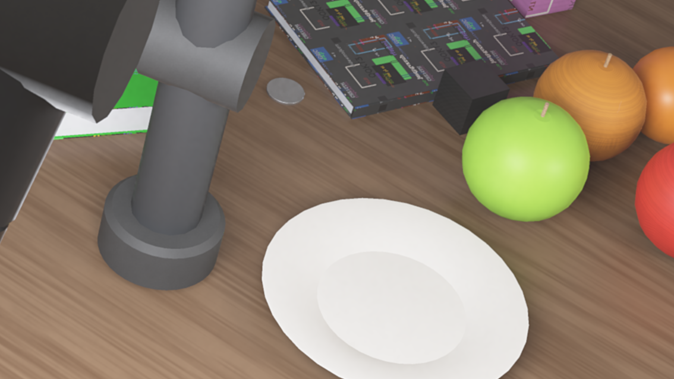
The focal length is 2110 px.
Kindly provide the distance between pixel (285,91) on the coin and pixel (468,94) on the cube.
122 millimeters.
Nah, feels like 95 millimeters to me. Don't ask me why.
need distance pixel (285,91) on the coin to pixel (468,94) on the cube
122 millimeters.
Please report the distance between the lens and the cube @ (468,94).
1409 millimeters.
